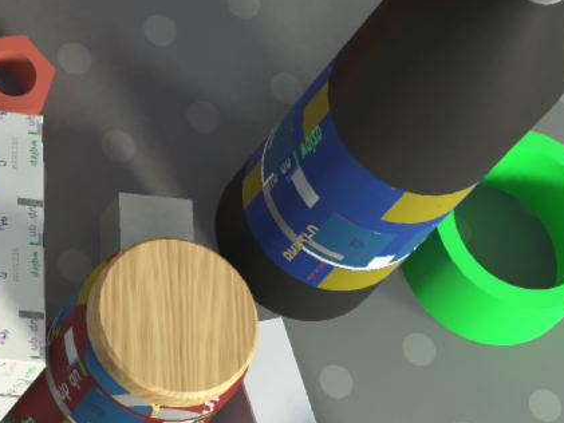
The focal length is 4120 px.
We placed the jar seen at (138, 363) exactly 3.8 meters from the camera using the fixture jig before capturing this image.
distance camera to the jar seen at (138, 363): 3.8 meters.
